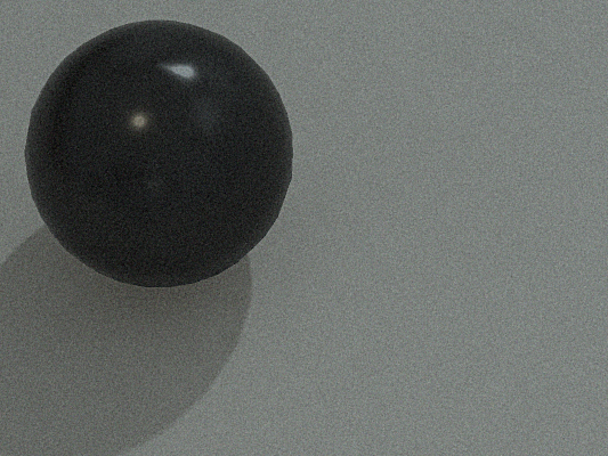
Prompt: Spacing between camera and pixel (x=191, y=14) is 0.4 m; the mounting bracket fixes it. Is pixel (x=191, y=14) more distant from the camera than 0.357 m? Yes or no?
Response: Yes.

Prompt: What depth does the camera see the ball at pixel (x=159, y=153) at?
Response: Around 0.32 m.

